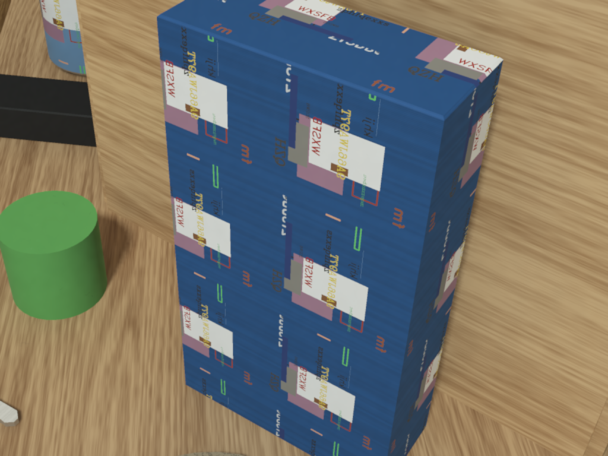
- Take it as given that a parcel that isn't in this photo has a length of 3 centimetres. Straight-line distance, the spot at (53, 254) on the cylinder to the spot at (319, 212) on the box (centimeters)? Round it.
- about 15 centimetres
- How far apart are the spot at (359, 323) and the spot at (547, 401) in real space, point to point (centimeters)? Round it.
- about 10 centimetres
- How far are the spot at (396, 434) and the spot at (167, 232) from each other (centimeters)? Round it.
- about 17 centimetres
